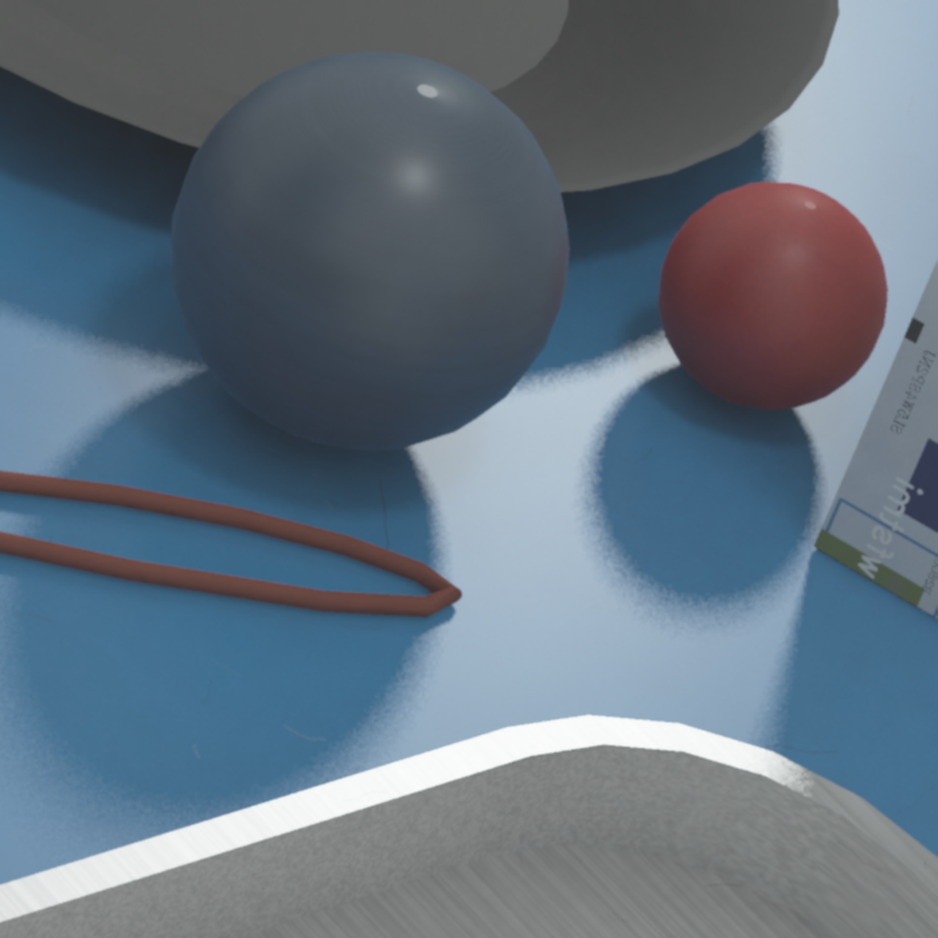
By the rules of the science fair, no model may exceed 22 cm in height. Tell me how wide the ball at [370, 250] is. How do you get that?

Depth: about 104.9 cm
Opposite edges: (181, 188), (556, 313)
Size in the image = sqrt((556 - 181)^2 + (313 - 188)^2) = 395 px
Focal length: about 6340 px
Physical size = depth * size in the image / focal length = 104.9 * 395 / 6340 = 6.5 cm
